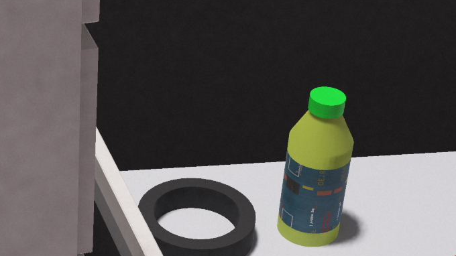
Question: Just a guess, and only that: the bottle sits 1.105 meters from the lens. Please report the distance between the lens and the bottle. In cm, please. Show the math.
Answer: Actual size ≈ 5.4 cm
Opposite edges: (285, 162), (348, 171)
Size in the image = √((348 − 285)² + (171 − 162)²) = 64 px
Focal length ≈ 1170 px
Depth = focal length × actual size / size in the image = 1170 × 5.4 / 64 = 98.7 cm
